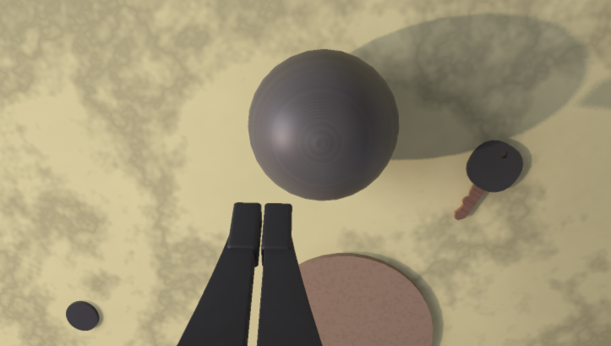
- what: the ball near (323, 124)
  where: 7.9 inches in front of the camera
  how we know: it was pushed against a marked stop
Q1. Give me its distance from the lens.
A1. The ball near (323, 124) is at a depth of 7.9 inches.

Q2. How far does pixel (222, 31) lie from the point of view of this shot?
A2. In camera coordinates, pixel (222, 31) has a depth of 10.6 inches.

